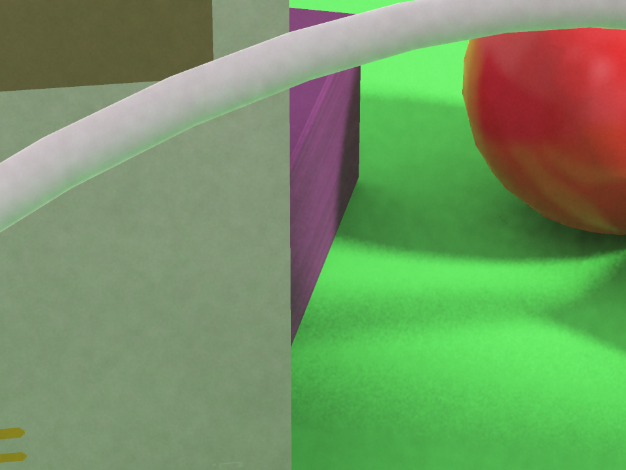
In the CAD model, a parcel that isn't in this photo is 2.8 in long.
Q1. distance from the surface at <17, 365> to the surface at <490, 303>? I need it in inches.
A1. 5.9 in

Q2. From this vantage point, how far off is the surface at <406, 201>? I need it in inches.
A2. 21.4 in

